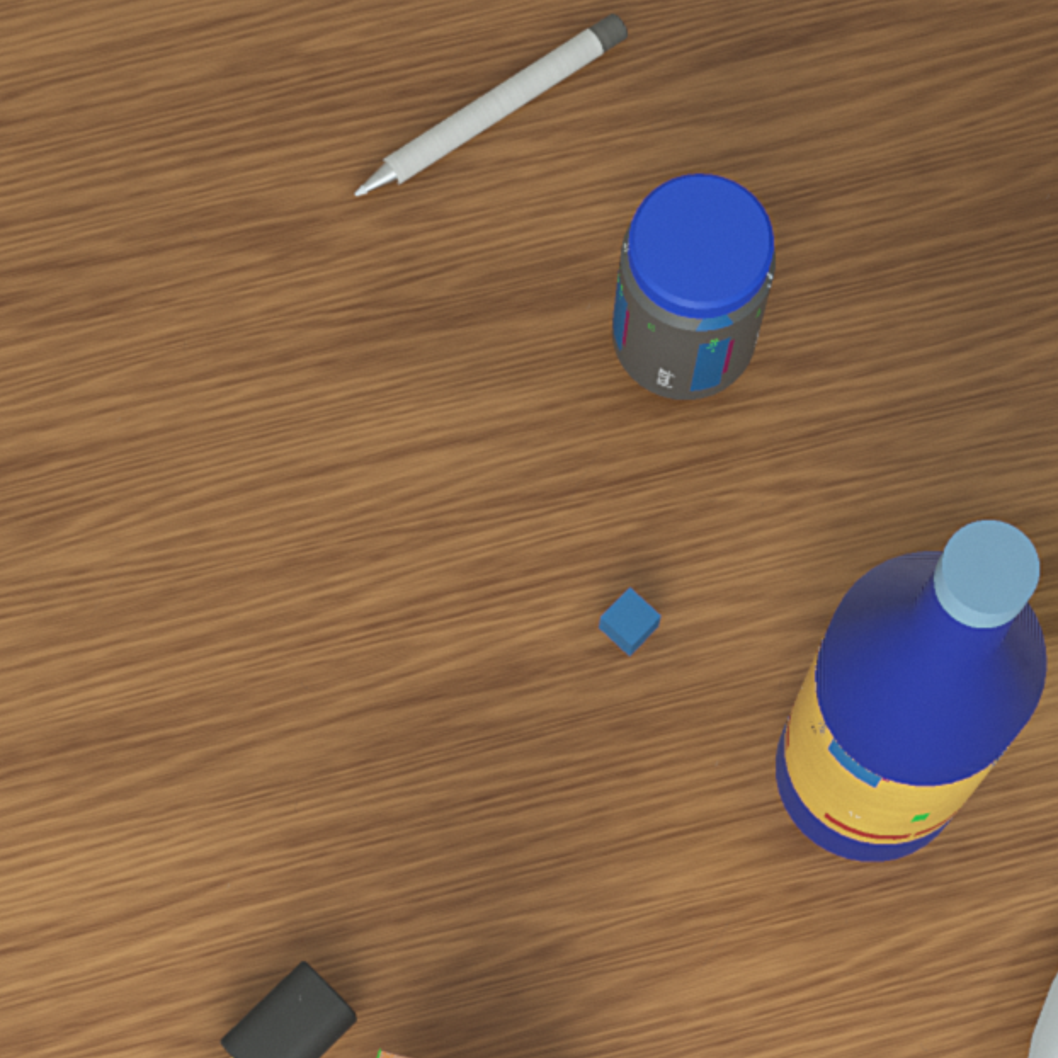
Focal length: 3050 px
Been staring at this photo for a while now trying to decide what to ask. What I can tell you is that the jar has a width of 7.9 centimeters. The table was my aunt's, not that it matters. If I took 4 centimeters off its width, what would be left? 3.9 centimeters
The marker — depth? 171.8 centimeters
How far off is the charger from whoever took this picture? 155.3 centimeters
